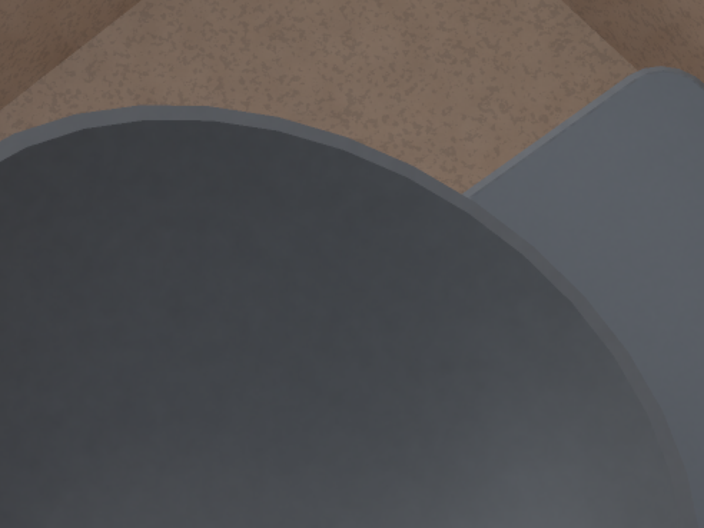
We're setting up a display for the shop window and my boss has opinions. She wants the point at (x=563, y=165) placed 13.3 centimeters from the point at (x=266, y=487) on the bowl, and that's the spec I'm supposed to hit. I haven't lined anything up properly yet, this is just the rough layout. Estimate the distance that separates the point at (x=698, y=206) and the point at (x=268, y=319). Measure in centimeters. About 8 centimeters.
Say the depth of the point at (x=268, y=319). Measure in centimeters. About 58 centimeters.
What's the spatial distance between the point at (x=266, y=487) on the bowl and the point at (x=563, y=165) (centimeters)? About 8 centimeters.
